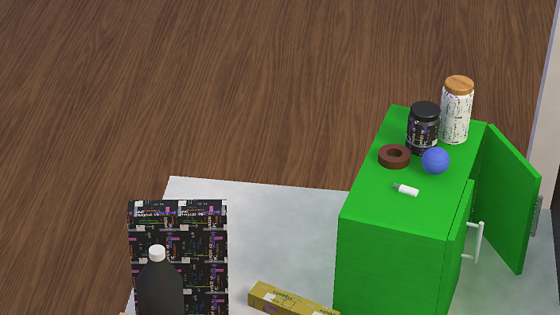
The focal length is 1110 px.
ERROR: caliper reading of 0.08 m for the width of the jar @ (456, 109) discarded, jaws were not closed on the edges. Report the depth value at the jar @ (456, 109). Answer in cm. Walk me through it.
Real size ≈ 6.3 cm
Edges: (439, 107), (470, 112)
Apparent size = √((470 − 439)² + (112 − 107)²) = 31 px
Distance from the camera = focal length × real size / apparent size = 1110 × 6.3 / 31 = 225.6 cm
